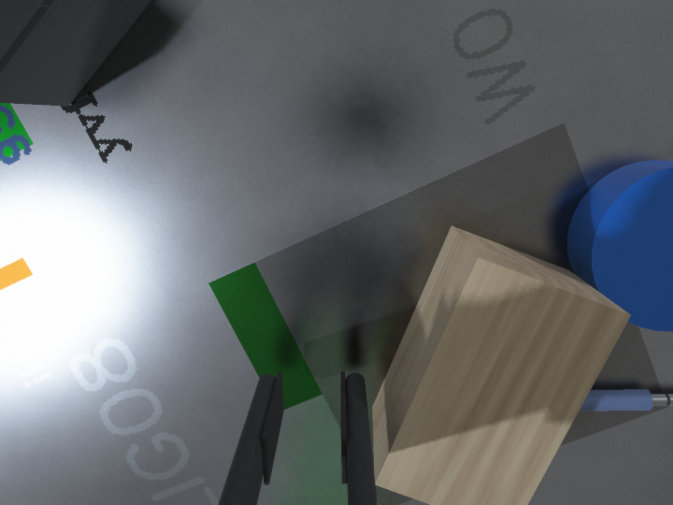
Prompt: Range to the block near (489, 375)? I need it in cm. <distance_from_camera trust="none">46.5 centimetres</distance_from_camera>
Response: ~13.6 centimeters

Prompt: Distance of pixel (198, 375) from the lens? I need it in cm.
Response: ~18.5 centimeters

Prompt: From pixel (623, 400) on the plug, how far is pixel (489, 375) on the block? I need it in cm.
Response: ~6.7 centimeters

